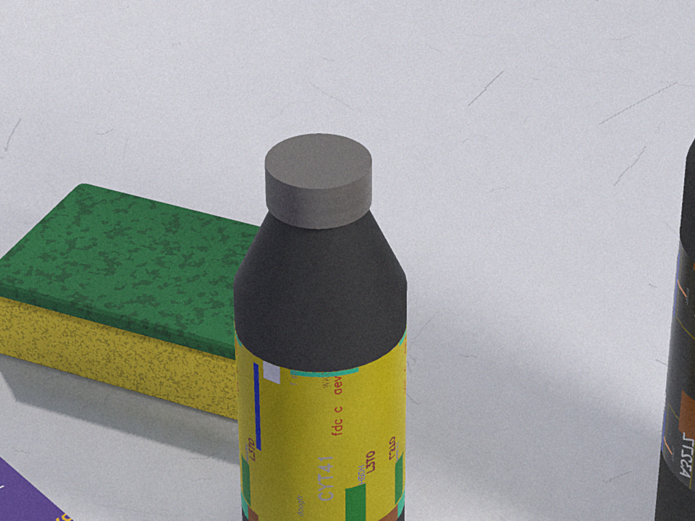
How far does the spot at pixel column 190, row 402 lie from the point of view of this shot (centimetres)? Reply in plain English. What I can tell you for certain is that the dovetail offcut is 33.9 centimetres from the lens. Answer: The distance from the camera to the spot at pixel column 190, row 402 is 78 centimetres.
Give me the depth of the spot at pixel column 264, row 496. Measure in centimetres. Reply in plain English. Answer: In camera coordinates, the spot at pixel column 264, row 496 has a depth of 69.7 centimetres.
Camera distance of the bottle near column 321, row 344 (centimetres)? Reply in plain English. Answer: In camera coordinates, the bottle near column 321, row 344 has a depth of 65.8 centimetres.
